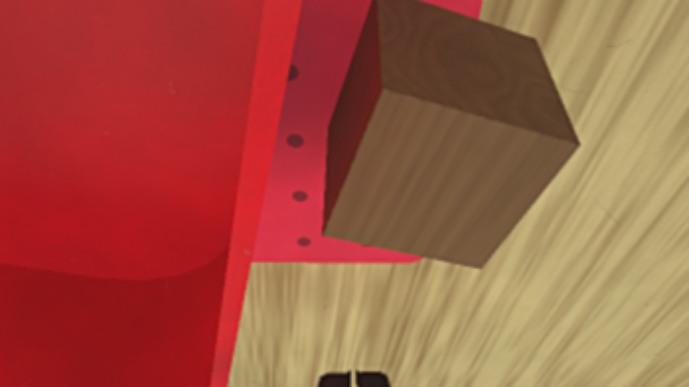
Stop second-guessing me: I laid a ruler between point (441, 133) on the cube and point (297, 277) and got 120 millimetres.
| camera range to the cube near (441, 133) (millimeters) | 109 |
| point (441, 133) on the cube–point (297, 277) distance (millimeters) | 120 |
